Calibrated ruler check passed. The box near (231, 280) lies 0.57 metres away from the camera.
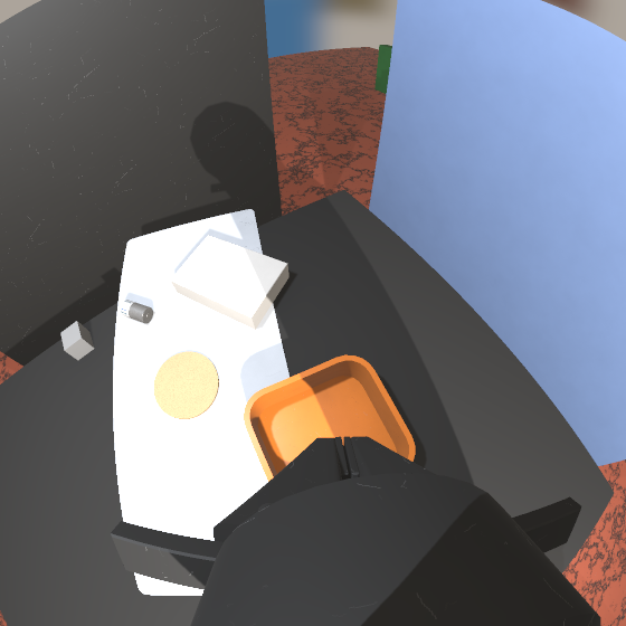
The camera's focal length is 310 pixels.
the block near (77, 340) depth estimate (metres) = 0.5
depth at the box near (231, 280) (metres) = 0.57
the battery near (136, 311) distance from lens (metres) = 0.55
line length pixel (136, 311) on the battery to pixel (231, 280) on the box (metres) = 0.205
